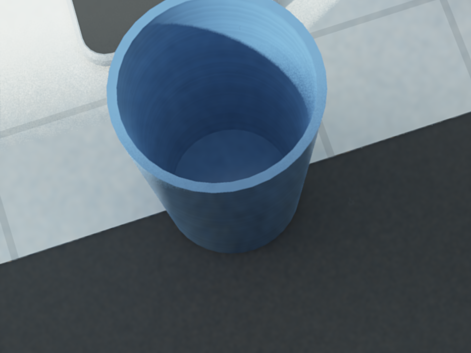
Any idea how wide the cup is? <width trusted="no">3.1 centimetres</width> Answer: 6.5 centimetres
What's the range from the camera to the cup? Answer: 68 centimetres
